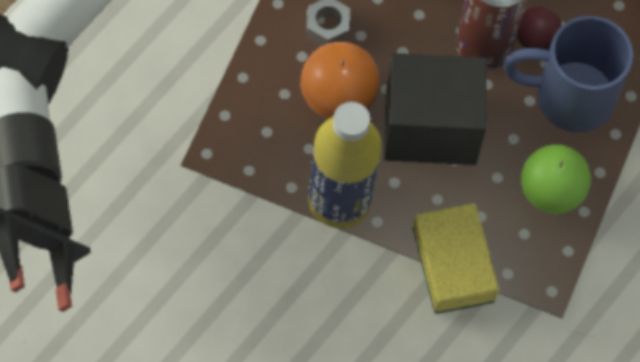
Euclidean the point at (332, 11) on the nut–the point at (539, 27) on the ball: 0.19 m.
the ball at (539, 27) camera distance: 2.22 m.
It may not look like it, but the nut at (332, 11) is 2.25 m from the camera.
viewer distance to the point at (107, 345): 2.12 m.
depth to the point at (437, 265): 2.13 m.
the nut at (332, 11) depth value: 2.25 m.
